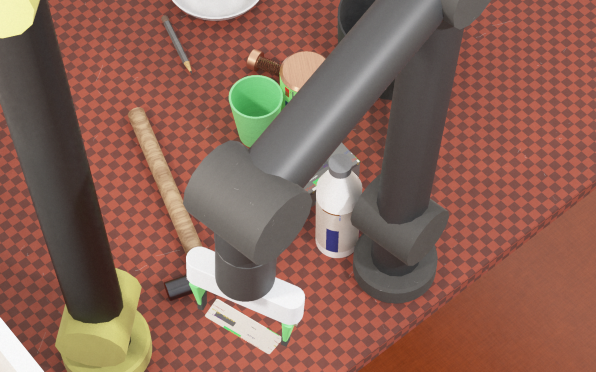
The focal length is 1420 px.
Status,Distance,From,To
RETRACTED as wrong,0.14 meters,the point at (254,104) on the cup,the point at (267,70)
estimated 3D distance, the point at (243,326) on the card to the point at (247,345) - 0.27 meters
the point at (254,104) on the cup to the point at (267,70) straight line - 0.08 meters
